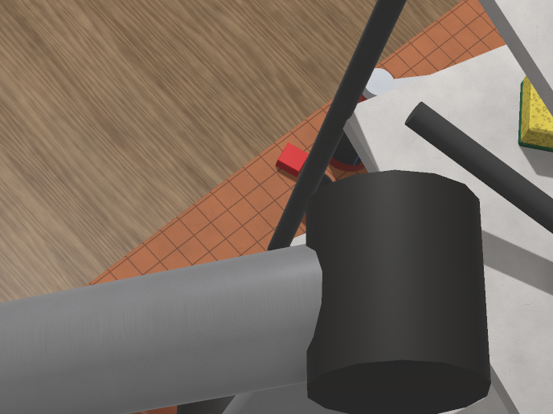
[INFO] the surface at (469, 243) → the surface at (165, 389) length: 18.6 centimeters.
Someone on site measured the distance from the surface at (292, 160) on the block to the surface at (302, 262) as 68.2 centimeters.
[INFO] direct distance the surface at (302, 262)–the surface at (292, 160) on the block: 68.2 centimeters.
